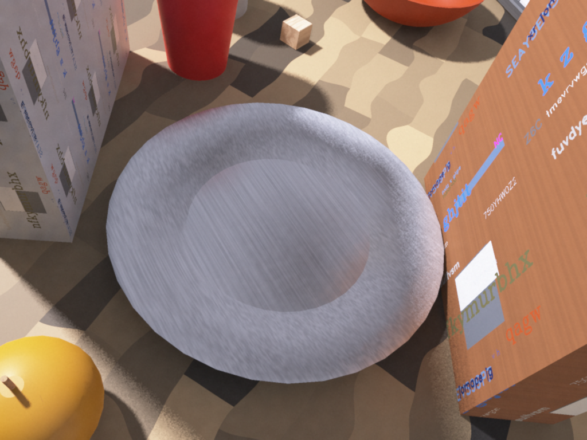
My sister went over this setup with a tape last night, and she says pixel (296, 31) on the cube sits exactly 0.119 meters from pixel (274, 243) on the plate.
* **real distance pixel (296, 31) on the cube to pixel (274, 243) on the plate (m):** 0.119
